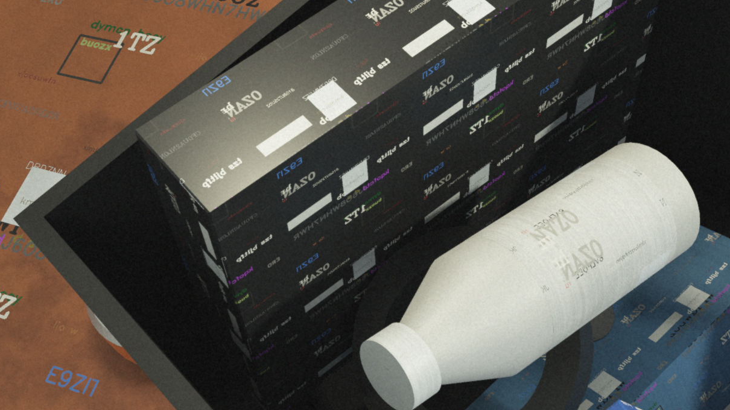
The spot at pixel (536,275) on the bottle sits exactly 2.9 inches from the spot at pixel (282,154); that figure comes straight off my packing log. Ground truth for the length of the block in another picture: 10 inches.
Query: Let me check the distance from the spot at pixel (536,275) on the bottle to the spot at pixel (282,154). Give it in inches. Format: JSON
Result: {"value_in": 2.9}
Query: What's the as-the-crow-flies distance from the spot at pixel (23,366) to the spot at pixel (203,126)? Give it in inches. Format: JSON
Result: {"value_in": 9.1}
